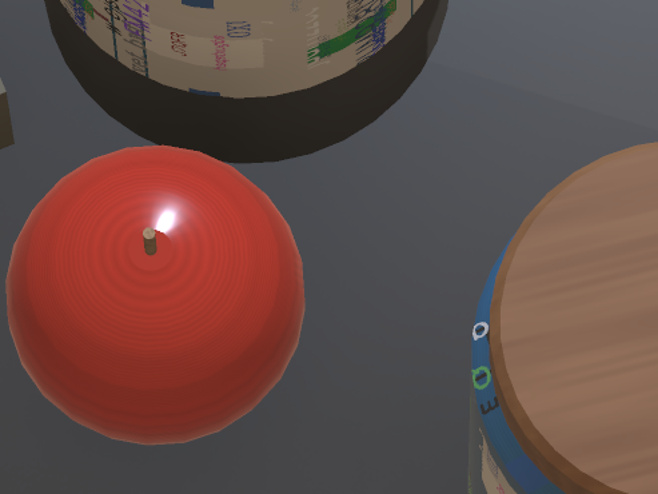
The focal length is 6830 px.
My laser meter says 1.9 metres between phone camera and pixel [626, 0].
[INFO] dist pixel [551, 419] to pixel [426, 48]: 0.2 metres
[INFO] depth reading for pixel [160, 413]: 1.8 metres
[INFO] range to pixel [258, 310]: 1.8 metres
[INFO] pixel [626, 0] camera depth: 1.9 metres
